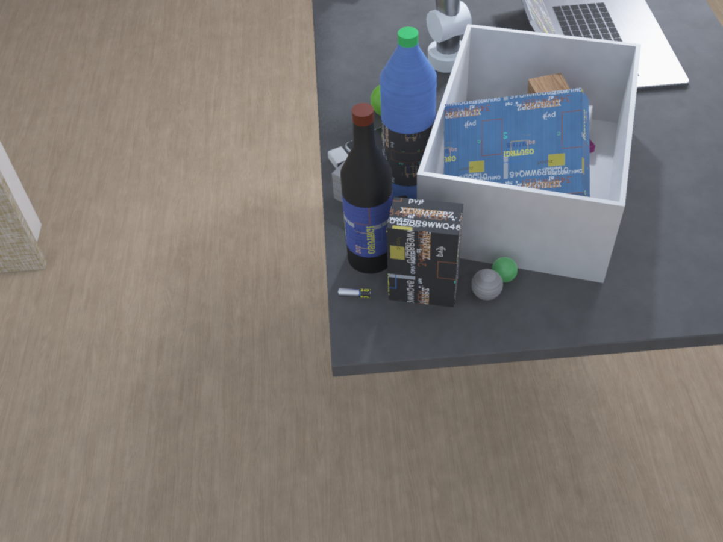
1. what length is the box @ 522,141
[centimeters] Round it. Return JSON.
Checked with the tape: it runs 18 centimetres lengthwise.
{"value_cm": 18}
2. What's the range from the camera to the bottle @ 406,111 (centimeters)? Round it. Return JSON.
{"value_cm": 103}
